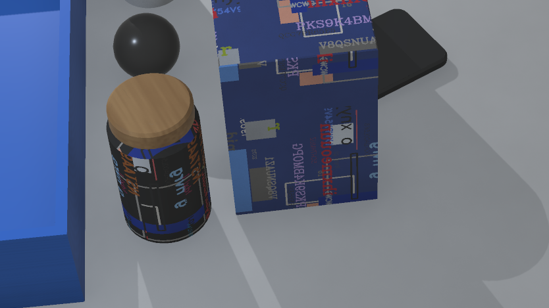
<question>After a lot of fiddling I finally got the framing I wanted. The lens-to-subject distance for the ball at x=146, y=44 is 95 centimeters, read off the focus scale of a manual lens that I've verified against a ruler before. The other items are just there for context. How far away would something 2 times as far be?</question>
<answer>190 centimeters</answer>
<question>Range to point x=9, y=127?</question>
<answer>95.8 centimeters</answer>
